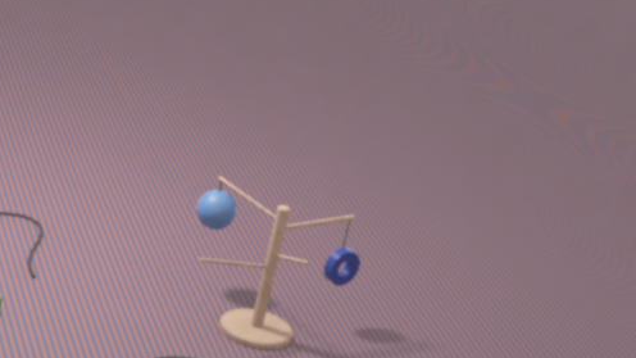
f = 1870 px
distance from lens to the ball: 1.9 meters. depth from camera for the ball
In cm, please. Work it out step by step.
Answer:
Depth ≈ 190.0 cm (from the question)
There's nothing to calculate: the depth is 190.0 cm.
